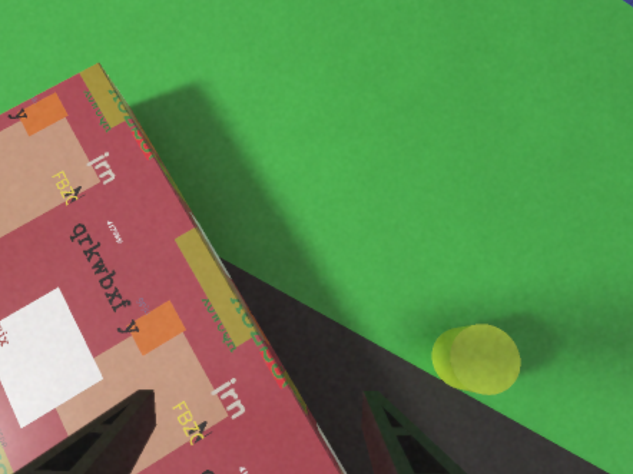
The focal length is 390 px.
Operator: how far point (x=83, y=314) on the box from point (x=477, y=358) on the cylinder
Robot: Approximately 17.8 centimetres.
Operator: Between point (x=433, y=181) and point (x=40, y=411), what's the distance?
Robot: Somewhere around 22.4 centimetres.
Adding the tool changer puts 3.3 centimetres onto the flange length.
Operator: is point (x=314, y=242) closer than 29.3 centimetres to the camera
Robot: yes
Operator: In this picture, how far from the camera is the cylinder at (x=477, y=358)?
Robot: It's 17.7 centimetres away.
